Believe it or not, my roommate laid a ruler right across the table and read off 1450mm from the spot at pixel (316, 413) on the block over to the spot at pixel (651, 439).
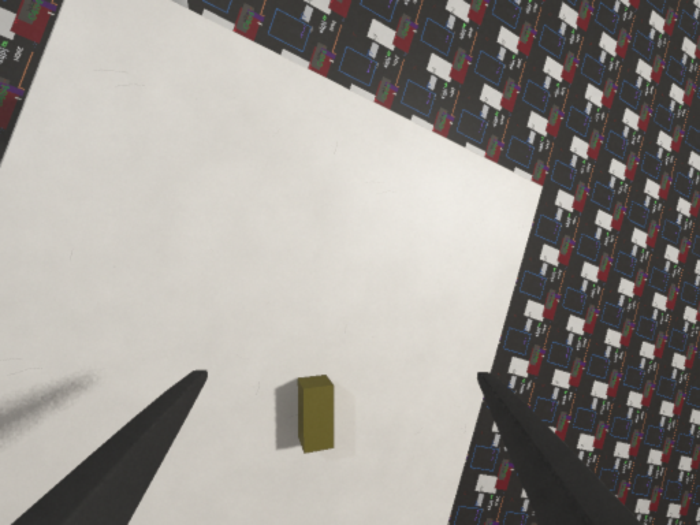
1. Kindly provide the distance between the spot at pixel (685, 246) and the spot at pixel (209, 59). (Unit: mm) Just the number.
1546
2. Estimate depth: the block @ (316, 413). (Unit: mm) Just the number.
252
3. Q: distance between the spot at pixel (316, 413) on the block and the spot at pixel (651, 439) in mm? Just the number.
1450
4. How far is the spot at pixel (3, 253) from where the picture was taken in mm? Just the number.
212
